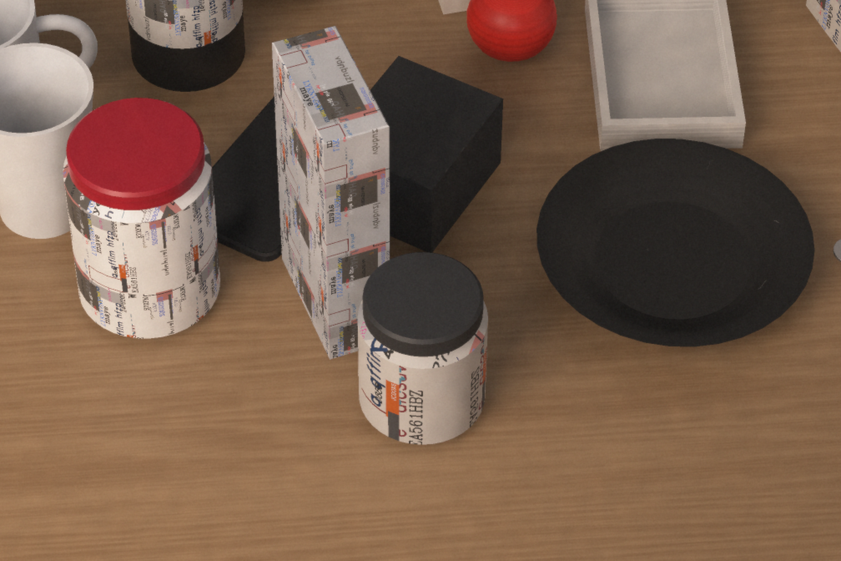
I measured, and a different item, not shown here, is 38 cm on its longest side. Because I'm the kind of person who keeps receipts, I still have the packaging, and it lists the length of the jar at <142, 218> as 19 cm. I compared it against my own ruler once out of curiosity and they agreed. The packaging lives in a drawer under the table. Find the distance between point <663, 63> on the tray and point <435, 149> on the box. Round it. The direct distance between point <663, 63> on the tray and point <435, 149> on the box works out to 27 cm.
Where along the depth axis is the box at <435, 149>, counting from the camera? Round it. Along the camera's viewing axis, the box at <435, 149> is 218 cm out.
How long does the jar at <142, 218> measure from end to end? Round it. The longest visible dimension of the jar at <142, 218> is 19 cm.
